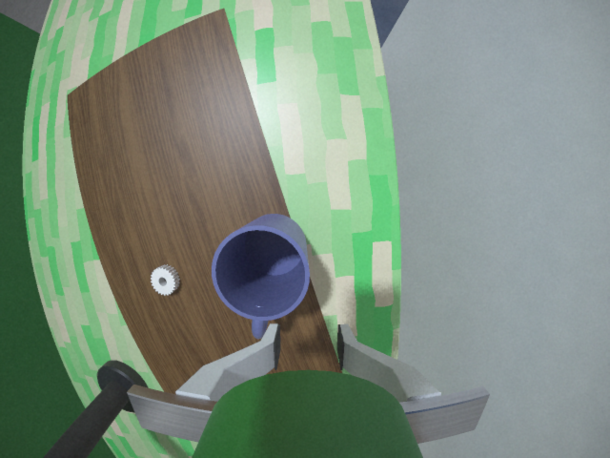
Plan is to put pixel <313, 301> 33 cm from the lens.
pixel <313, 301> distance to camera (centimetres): 30
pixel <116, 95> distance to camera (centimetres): 26
